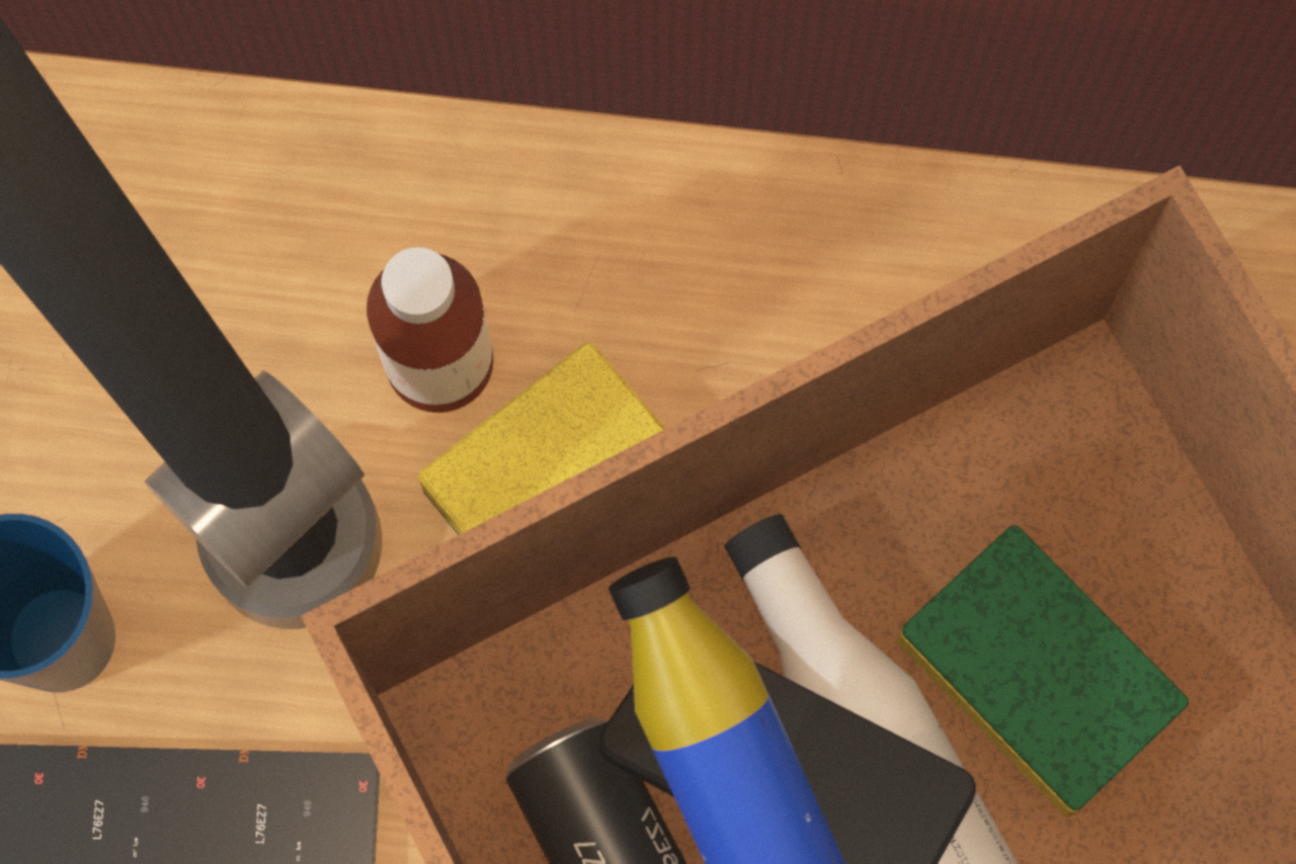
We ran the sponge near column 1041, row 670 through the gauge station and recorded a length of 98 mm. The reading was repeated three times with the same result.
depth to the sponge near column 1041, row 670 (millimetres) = 1017
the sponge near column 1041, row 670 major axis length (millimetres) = 98
